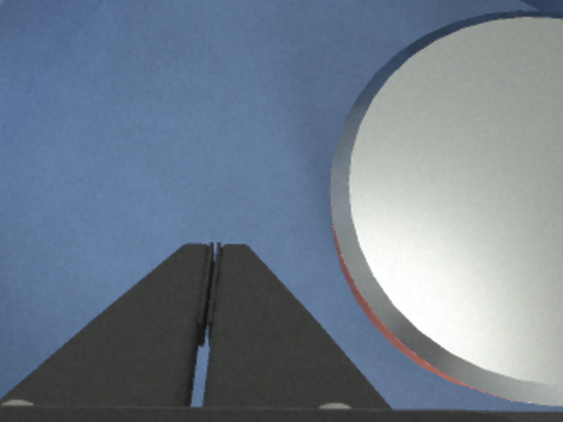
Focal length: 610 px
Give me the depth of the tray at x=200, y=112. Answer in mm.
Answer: 175
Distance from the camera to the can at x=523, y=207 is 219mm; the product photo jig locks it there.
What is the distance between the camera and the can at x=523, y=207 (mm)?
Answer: 219
